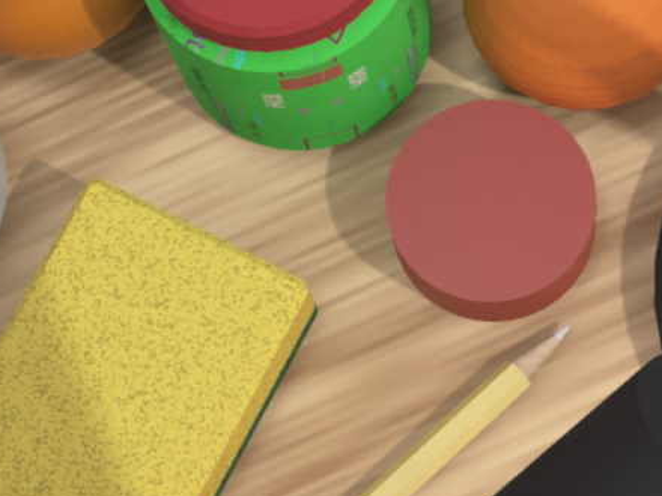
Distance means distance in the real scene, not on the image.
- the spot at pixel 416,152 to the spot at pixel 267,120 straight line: 39 millimetres
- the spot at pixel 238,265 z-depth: 646 millimetres
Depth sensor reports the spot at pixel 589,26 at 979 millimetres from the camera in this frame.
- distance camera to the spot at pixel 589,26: 979 millimetres
